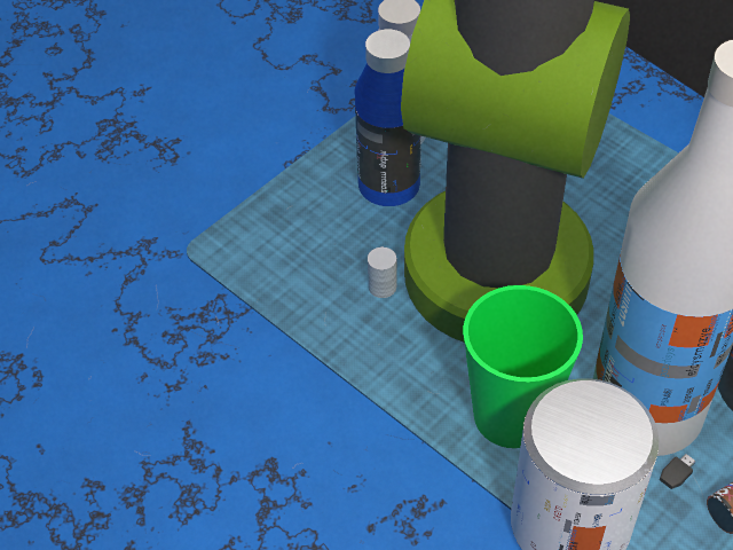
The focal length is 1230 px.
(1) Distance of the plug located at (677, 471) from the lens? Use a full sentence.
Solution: Relative to the camera, the plug located at (677, 471) sits at a depth of 30.5 in.
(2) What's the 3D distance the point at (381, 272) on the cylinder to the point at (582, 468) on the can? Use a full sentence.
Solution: The 3D distance between the point at (381, 272) on the cylinder and the point at (582, 468) on the can comes to 9.5 in.
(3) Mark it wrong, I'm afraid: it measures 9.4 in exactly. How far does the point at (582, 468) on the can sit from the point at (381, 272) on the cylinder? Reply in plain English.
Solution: Straight-line distance, the point at (381, 272) on the cylinder to the point at (582, 468) on the can: 9.4 in.
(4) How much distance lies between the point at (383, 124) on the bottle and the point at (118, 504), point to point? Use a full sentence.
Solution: A string stretched from the point at (383, 124) on the bottle to the point at (118, 504) would measure 12.2 in.
